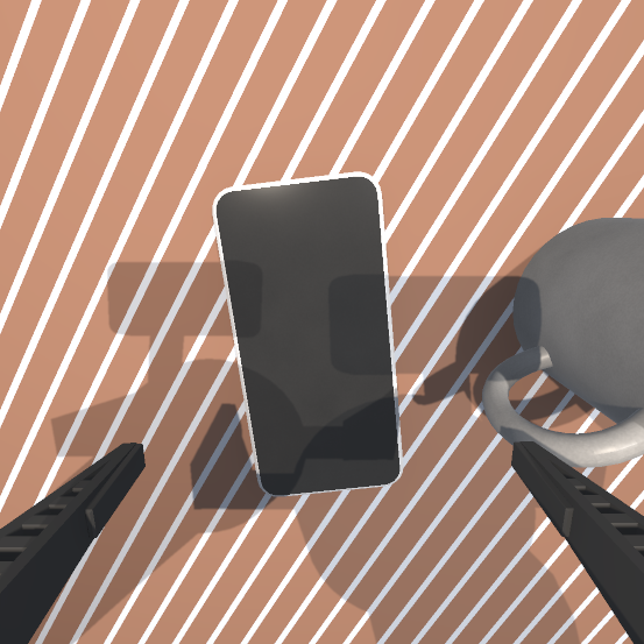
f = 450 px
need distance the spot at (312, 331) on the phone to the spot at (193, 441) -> The distance is about 87 millimetres.
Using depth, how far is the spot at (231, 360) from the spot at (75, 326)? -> About 76 millimetres, straight-line.
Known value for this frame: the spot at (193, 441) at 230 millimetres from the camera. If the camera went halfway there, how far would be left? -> That comes to 115 millimetres.
